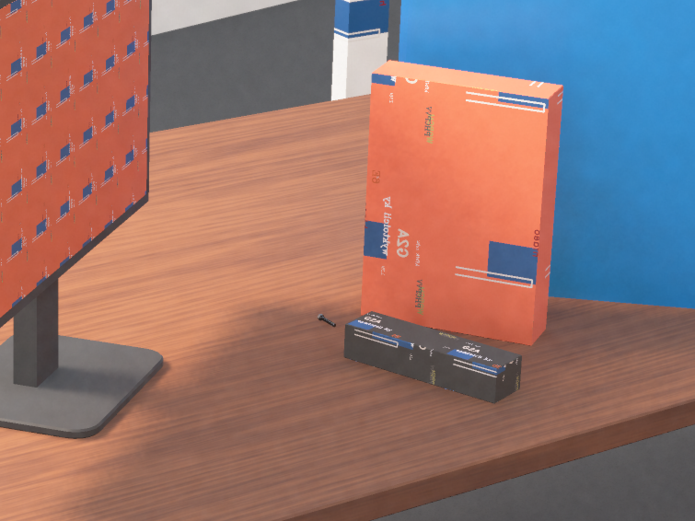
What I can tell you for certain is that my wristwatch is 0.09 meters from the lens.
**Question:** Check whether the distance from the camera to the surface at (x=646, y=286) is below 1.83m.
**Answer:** no

